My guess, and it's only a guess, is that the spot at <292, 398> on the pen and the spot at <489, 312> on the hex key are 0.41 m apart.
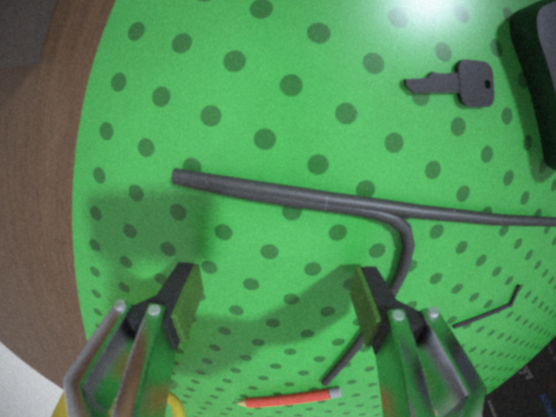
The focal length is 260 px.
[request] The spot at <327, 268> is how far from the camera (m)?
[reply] around 0.12 m
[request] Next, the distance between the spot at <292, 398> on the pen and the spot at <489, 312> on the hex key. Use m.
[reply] around 0.17 m
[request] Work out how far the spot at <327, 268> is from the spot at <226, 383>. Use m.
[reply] around 0.14 m
